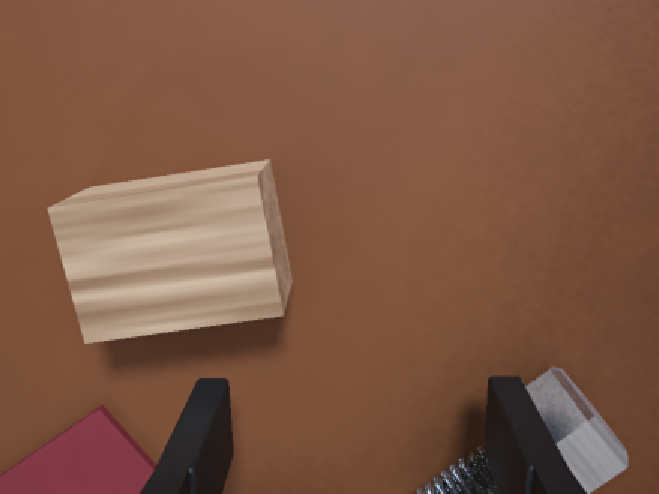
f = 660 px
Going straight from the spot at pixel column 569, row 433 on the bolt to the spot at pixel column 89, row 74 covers 128 mm.
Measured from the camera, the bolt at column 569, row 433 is 136 mm away.
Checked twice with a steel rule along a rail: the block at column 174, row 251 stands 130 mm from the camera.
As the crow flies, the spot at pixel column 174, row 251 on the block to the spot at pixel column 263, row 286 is 19 mm.
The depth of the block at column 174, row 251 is 130 mm.
